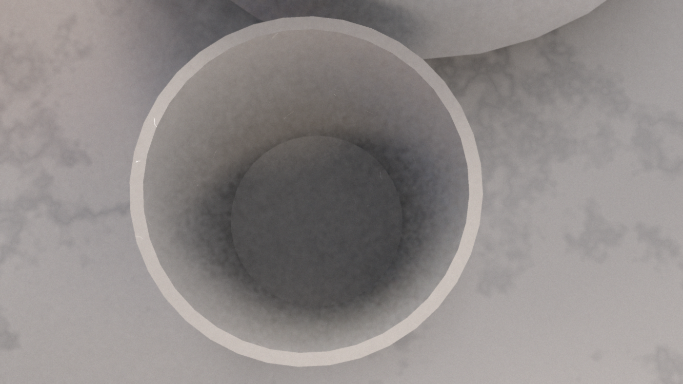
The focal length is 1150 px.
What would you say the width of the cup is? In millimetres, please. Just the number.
78
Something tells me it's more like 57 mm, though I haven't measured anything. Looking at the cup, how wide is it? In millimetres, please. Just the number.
78
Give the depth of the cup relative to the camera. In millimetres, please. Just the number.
328
